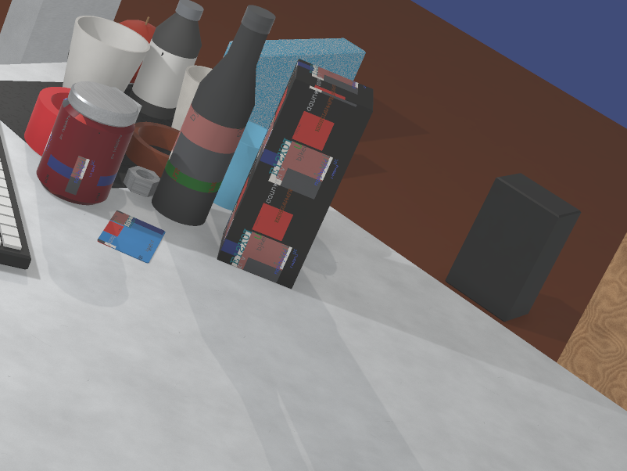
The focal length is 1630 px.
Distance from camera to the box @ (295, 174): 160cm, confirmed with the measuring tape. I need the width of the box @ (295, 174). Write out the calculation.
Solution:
Depth = 160.0 cm (from the question)
Edge pixels: (255, 157), (335, 191)
Size in pixels = √((335 − 255)² + (191 − 157)²) = 87 px
True size = depth × size in pixels / focal length = 160.0 × 87 / 1630 = 8.5 cm
